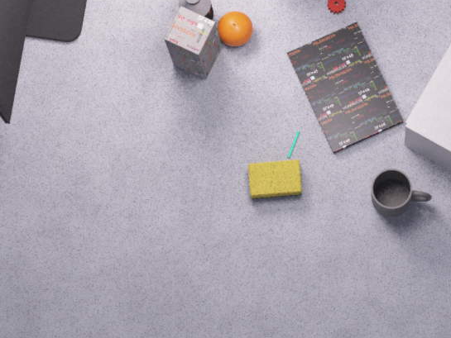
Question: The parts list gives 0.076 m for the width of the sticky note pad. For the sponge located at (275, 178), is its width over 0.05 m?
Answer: Yep.

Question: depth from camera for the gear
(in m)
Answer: Around 4.48 m.

